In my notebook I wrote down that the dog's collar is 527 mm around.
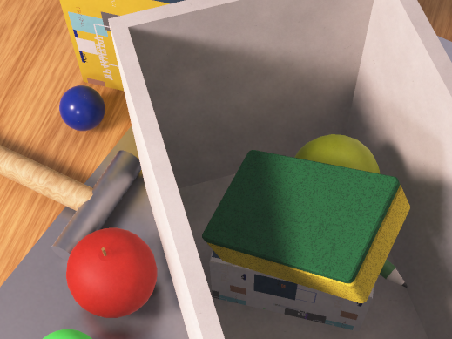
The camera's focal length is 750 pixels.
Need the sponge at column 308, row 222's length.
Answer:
Estimated 116 mm.
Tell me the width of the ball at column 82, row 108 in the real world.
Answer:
About 42 mm.
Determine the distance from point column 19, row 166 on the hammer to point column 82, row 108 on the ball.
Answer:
79 mm
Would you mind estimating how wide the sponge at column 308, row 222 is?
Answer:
I'd estimate 78 mm.
